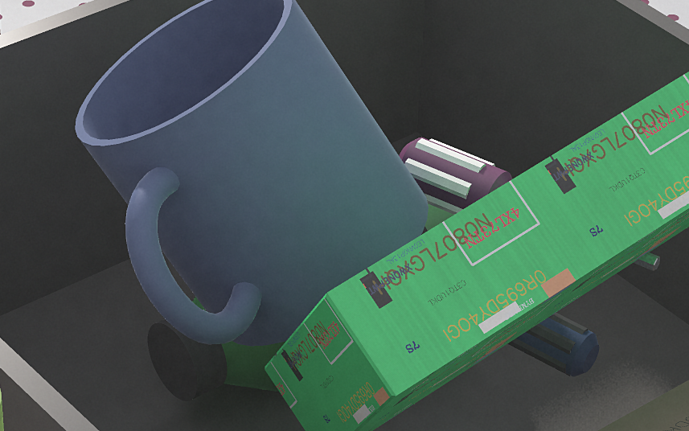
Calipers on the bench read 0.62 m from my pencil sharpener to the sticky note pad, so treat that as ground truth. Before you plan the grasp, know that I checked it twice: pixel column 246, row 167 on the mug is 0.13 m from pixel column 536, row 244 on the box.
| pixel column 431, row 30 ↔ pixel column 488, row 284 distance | 0.37 m |
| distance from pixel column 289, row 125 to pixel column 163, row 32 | 0.1 m |
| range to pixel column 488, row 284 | 0.88 m |
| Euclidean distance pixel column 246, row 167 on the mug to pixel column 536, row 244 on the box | 0.13 m |
